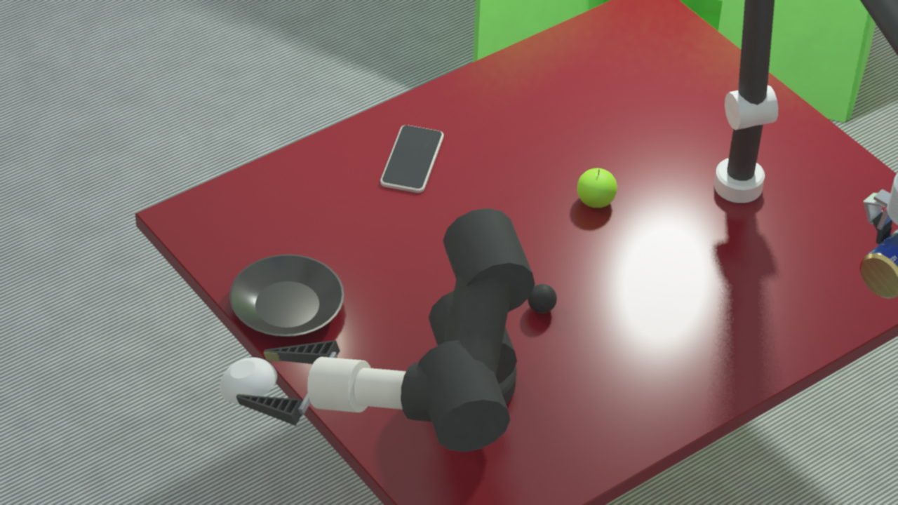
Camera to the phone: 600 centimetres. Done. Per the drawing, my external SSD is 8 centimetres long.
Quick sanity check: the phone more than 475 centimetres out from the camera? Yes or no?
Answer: yes
